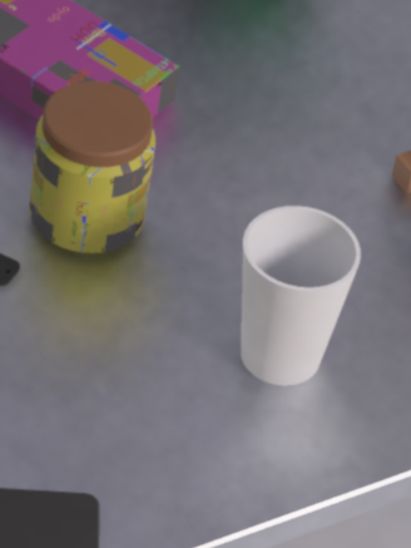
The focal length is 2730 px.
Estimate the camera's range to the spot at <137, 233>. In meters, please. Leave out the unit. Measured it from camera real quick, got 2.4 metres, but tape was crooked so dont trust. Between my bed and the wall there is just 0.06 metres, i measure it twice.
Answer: 2.09
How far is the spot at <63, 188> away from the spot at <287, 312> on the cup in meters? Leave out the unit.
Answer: 0.21
